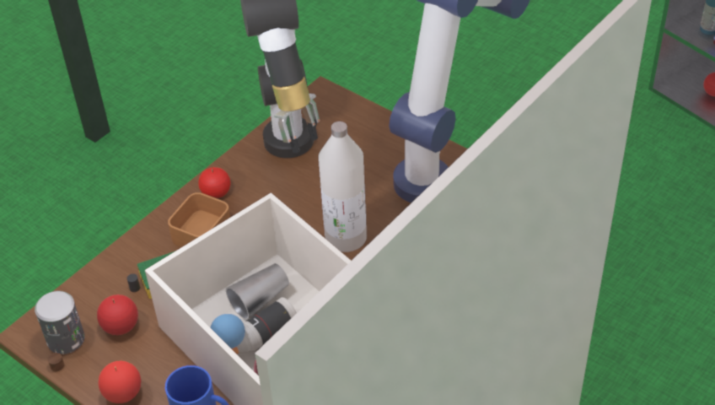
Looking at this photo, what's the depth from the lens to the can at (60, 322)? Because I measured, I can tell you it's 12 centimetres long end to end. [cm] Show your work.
True size = 12.0 cm (given)
Opposite edges: (50, 293), (69, 351)
Apparent size = √((69 - 50)² + (351 - 293)²) = 61 px
Focal length ≈ 1160 px
Distance from the camera = focal length × true size / apparent size = 1160 × 12.0 / 61 = 228.2 cm
